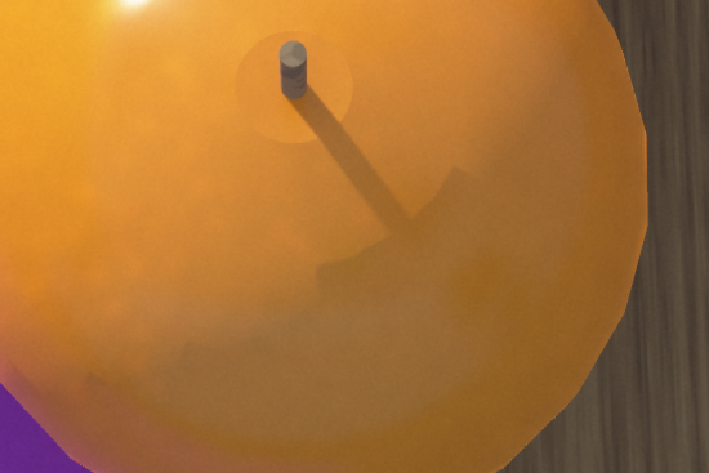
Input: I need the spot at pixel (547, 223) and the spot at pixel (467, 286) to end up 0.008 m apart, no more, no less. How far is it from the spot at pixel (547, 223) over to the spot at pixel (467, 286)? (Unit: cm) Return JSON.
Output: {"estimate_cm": 1.1}
